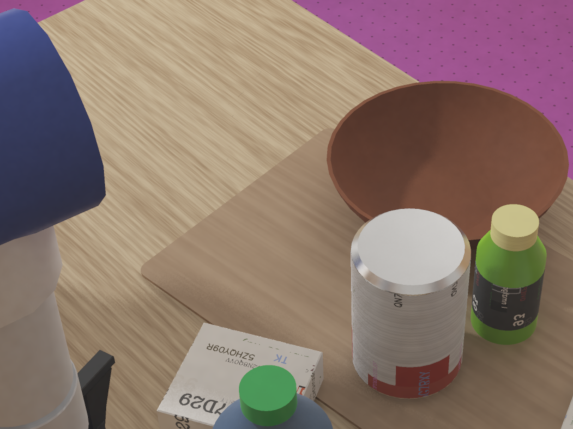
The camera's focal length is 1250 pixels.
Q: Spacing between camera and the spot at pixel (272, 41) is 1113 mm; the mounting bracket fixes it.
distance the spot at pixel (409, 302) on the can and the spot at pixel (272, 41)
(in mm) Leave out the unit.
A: 429
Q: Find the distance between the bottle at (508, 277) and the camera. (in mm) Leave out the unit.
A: 802
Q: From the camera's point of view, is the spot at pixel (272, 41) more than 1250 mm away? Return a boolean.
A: false
